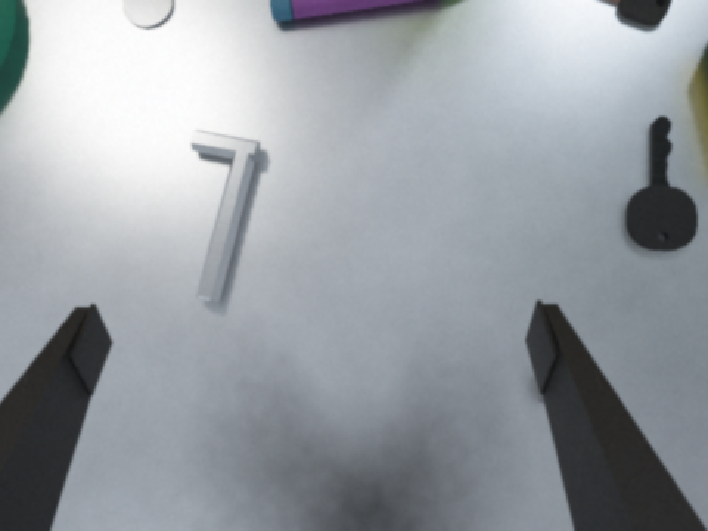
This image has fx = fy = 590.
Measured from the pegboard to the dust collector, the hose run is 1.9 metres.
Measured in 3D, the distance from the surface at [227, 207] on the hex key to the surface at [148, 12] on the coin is 0.099 metres.
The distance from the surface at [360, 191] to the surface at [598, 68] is 0.111 metres.
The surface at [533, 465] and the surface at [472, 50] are 0.169 metres apart.
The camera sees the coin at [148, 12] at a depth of 0.258 metres.
